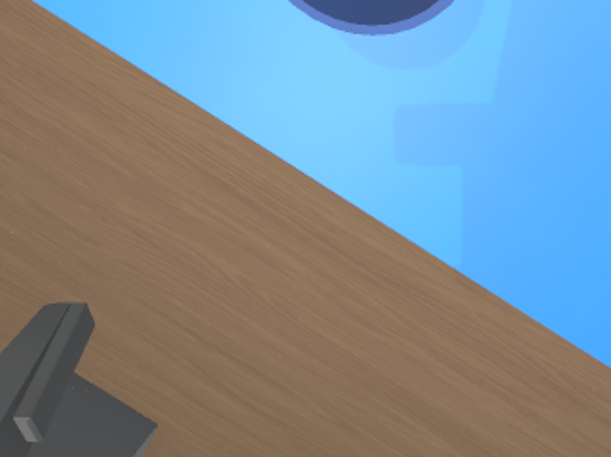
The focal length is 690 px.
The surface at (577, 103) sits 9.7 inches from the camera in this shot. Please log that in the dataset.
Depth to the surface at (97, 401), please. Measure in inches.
75.8

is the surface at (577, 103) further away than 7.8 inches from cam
yep

